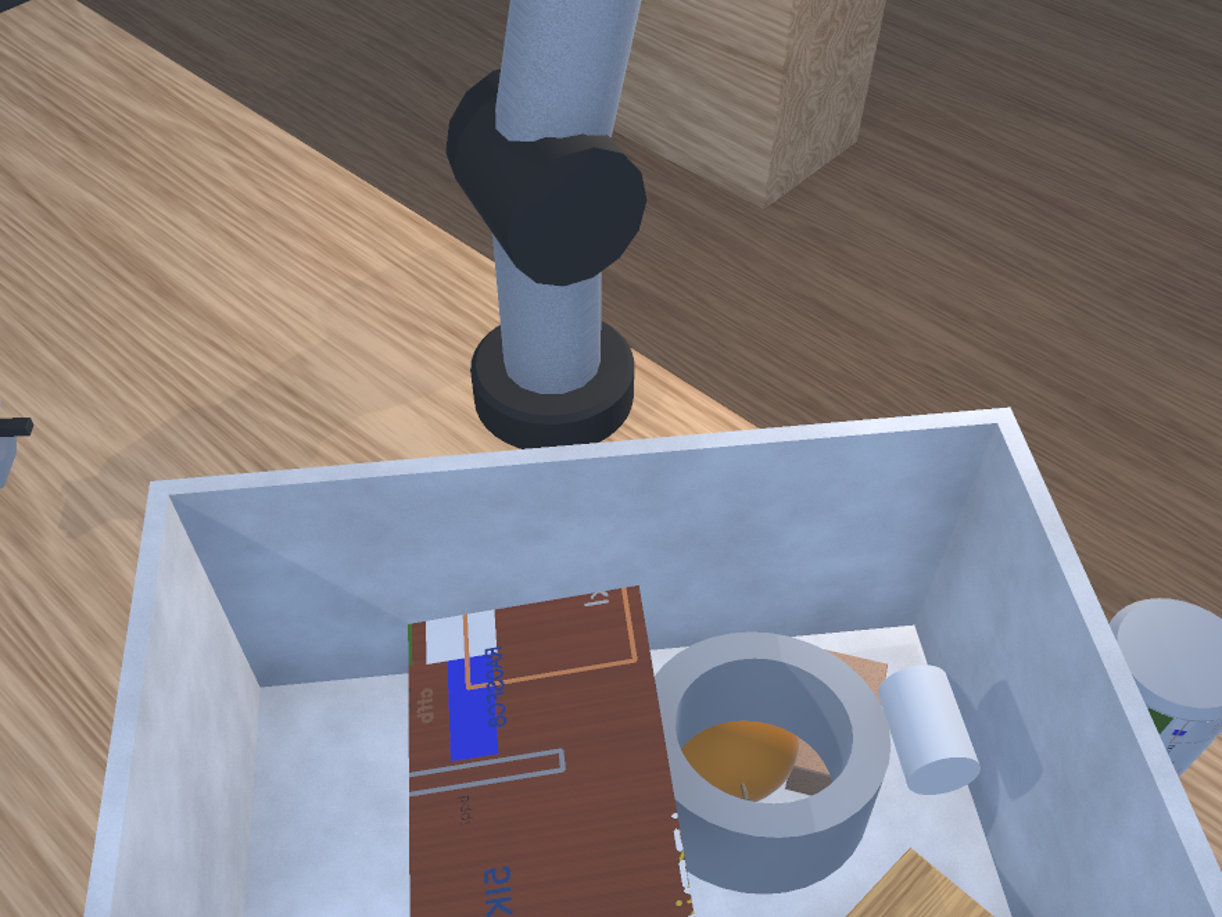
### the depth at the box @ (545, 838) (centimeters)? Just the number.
38.4

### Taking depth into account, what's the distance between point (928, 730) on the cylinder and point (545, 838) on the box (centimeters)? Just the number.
17.4

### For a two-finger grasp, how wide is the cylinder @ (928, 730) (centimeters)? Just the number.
2.9

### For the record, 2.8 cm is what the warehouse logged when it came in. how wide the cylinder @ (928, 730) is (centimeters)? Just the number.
2.8

